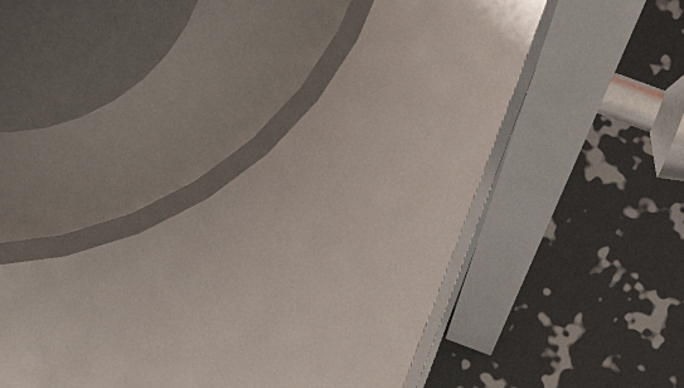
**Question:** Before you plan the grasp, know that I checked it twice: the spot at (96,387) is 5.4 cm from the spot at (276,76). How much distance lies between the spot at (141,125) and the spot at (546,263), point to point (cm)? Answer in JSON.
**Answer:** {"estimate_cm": 40.5}

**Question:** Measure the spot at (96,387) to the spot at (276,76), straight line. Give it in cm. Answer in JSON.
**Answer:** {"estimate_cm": 5.4}

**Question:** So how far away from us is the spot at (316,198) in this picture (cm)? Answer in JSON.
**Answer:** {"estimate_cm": 40.1}

